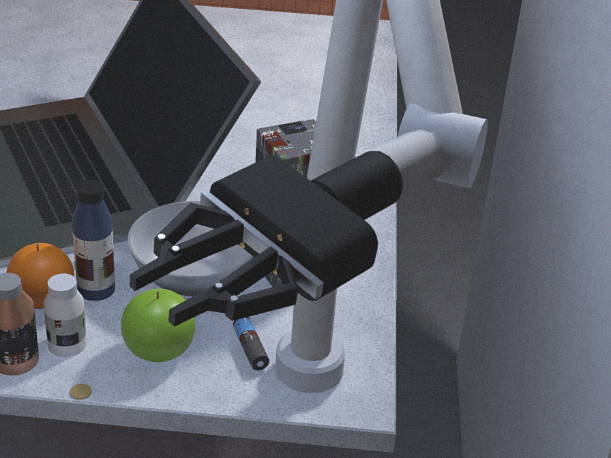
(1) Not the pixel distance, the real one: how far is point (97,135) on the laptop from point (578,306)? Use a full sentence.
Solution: The direct distance between point (97,135) on the laptop and point (578,306) works out to 69.8 centimetres.
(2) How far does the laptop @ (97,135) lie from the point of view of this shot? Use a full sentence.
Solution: The depth at the laptop @ (97,135) is 157.9 centimetres.
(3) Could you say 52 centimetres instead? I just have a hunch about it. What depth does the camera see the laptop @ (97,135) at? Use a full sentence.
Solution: The distance from the camera to the laptop @ (97,135) is 157.9 centimetres.
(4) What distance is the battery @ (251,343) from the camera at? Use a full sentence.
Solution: The battery @ (251,343) sits 122.2 centimetres from the camera.
